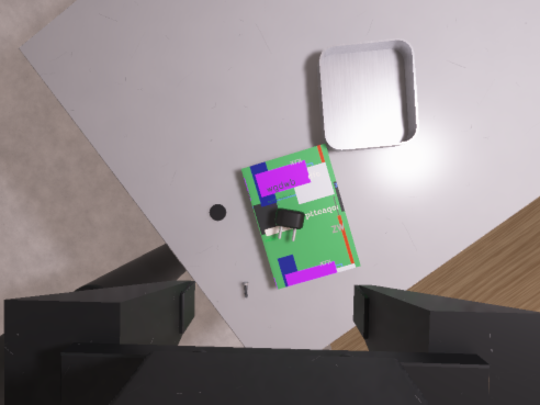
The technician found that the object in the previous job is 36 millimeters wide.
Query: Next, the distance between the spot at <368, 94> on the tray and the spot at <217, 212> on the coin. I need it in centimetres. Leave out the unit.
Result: 27.4
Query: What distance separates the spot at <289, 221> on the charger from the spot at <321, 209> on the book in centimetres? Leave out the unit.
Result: 5.4
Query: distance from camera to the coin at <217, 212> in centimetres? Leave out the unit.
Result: 48.4
